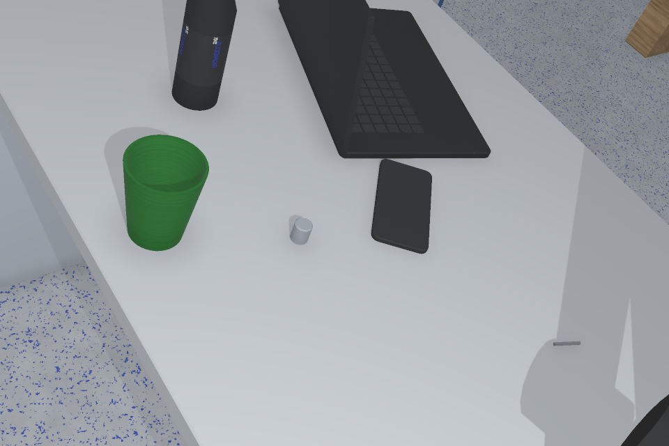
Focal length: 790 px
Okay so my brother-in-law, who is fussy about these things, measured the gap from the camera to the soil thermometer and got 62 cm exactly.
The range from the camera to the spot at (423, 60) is 122.2 cm.
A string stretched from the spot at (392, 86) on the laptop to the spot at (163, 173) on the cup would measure 43.2 cm.
